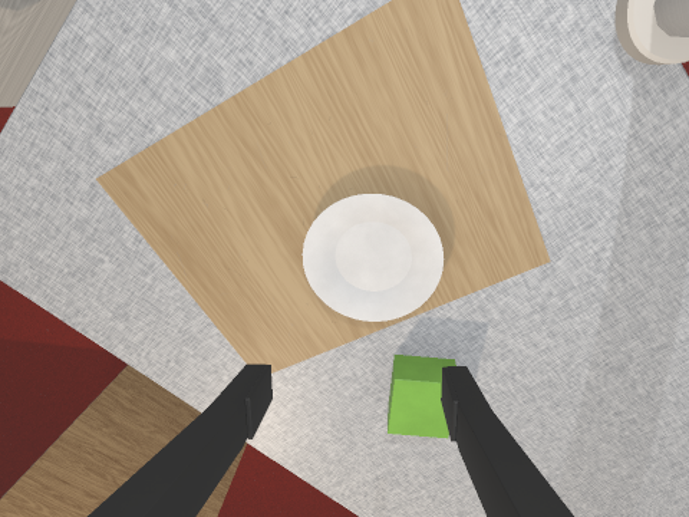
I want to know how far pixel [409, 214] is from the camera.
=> 35.8 cm
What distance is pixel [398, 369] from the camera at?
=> 42.3 cm
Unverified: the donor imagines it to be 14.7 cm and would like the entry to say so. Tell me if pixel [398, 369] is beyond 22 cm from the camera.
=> Yes
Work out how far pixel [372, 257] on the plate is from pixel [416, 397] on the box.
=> 16.8 cm
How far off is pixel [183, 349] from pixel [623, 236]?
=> 51.6 cm
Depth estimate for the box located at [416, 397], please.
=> 41.7 cm
